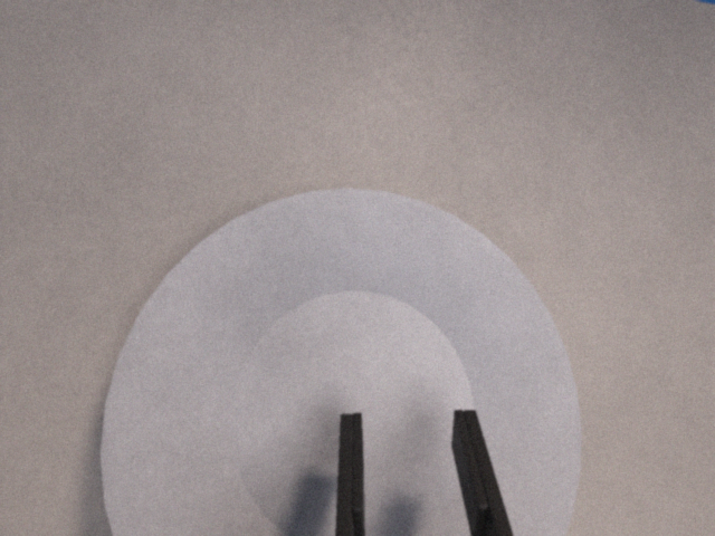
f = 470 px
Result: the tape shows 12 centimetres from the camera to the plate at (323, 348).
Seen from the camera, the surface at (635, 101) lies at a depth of 17 centimetres.
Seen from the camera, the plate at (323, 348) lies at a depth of 12 centimetres.
